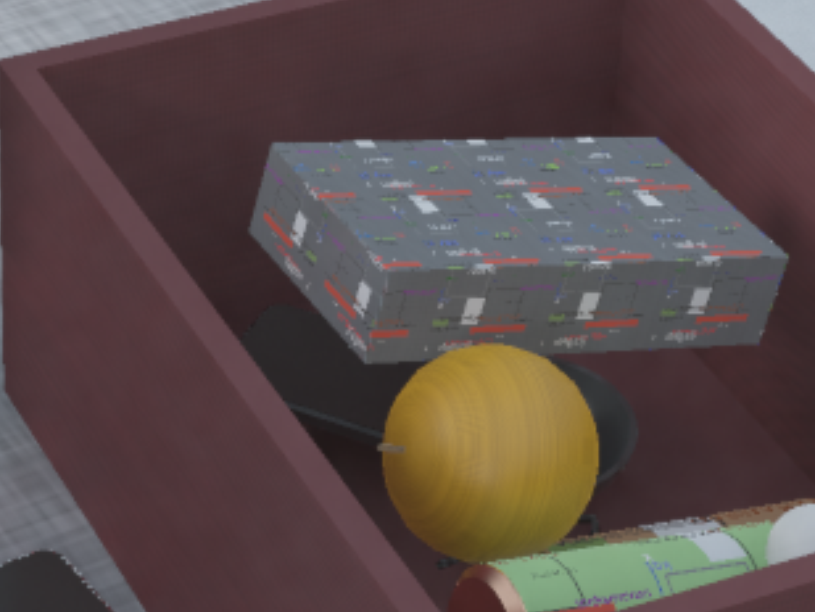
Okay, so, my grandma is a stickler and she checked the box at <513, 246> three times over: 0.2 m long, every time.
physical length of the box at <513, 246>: 0.2 m.
